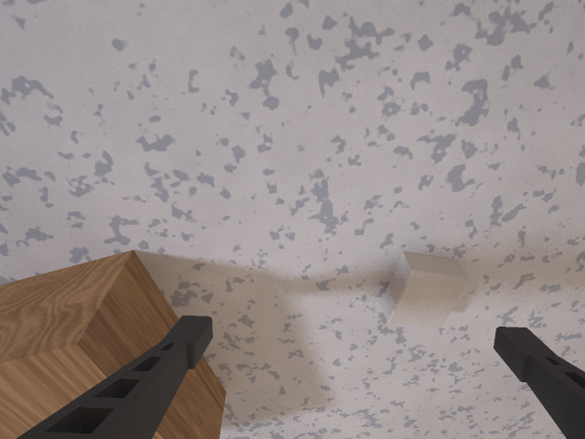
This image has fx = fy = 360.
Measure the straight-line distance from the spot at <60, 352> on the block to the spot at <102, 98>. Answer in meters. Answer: About 0.07 metres
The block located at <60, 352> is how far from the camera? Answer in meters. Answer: About 0.1 metres
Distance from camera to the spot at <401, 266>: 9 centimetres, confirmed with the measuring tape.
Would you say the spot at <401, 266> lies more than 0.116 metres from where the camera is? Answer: No
